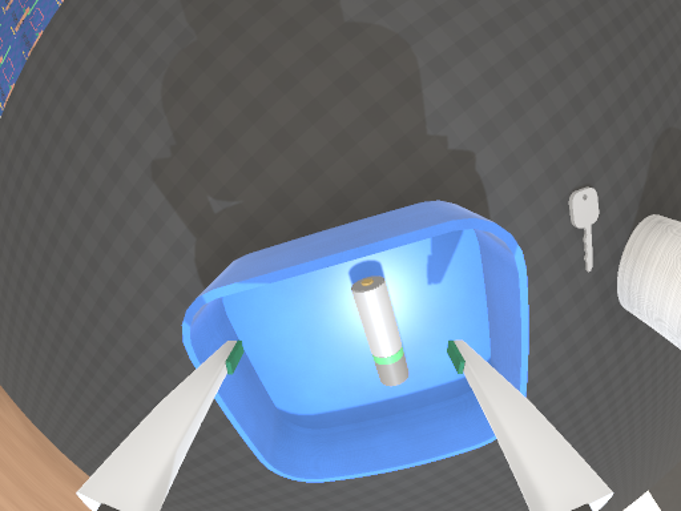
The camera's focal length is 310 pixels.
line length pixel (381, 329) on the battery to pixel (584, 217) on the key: 5.8 in.
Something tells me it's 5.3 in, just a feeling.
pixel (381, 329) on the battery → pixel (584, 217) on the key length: 5.8 in.
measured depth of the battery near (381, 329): 6.3 in.
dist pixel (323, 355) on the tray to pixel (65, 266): 8.2 in.
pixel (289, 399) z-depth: 7.8 in.
